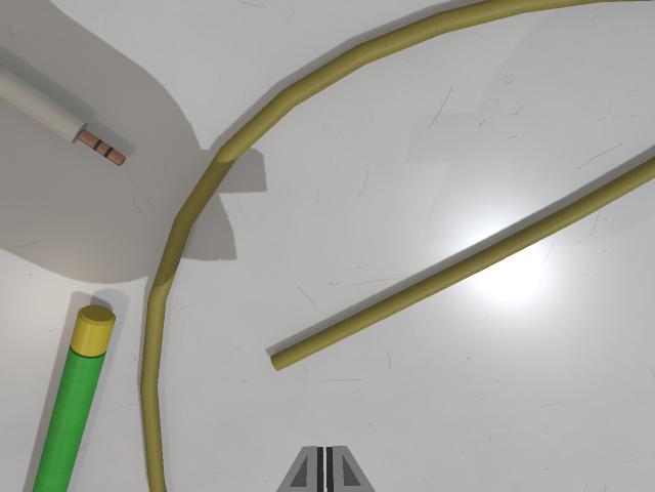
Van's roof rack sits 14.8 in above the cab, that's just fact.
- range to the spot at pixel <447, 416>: 8.1 in
